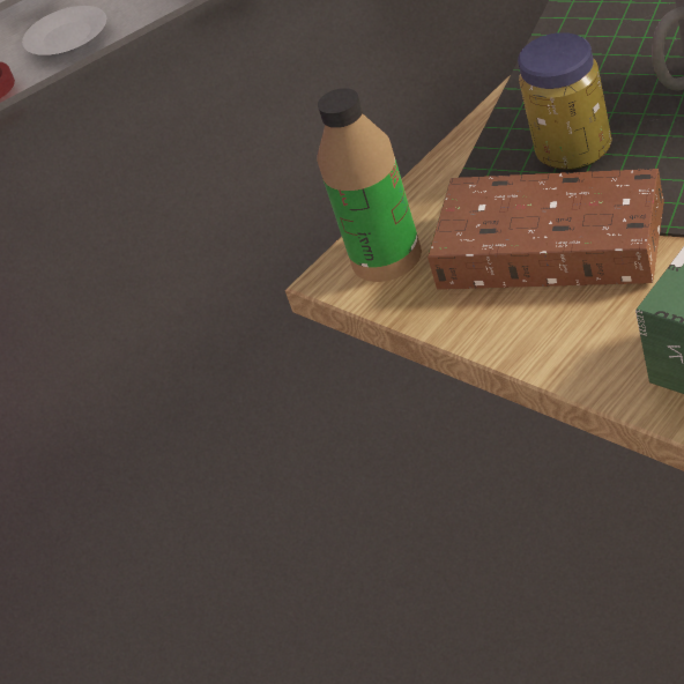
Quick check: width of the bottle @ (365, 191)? 5.4 cm
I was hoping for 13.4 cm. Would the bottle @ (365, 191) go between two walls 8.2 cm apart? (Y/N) Y
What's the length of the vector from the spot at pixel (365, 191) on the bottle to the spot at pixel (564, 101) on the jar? 17.4 cm
